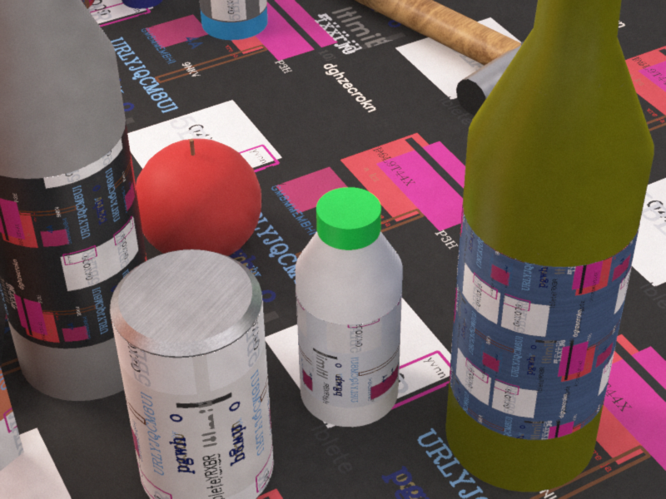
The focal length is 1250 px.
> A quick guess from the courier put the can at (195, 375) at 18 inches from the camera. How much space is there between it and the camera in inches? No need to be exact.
Around 21 inches.
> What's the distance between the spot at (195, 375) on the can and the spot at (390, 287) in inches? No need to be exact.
Around 4 inches.
